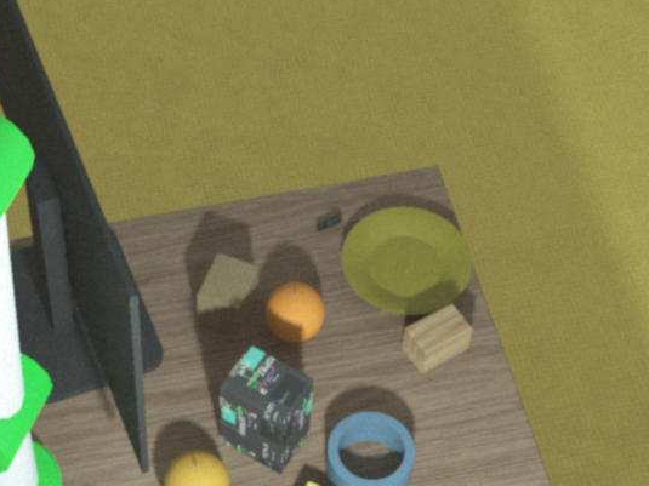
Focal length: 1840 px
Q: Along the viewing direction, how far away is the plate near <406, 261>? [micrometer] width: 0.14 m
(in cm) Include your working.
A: Real size = 14.0 cm (given)
Edges: (342, 261), (471, 261)
Size in pixels = 471 - 342 = 129 px
Distance = focal length × real size / size in pixels = 1840 × 14.0 / 129 = 199.7 cm
